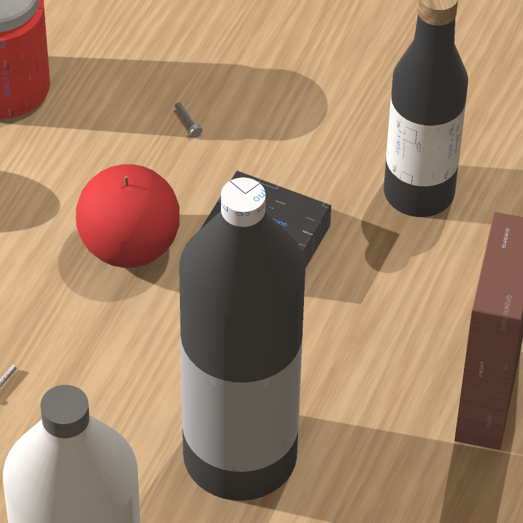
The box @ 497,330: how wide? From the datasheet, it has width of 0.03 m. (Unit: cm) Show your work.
Physical size = 3.0 cm, as given
There's nothing to calculate: the width is 3.0 cm.
